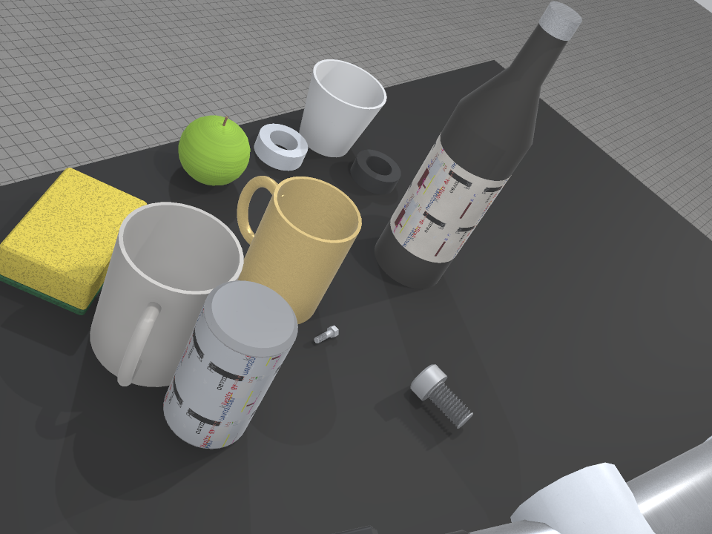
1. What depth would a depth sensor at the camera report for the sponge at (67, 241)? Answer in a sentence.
The sponge at (67, 241) is at a depth of 64.1 centimeters.
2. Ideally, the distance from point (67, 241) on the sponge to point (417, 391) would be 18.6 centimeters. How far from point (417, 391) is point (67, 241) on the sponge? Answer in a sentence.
Taking depth into account, point (67, 241) on the sponge and point (417, 391) are 31.7 centimeters apart.
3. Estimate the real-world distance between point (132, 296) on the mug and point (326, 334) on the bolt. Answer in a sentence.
The vector from point (132, 296) on the mug to point (326, 334) on the bolt has a length of 21 centimeters.
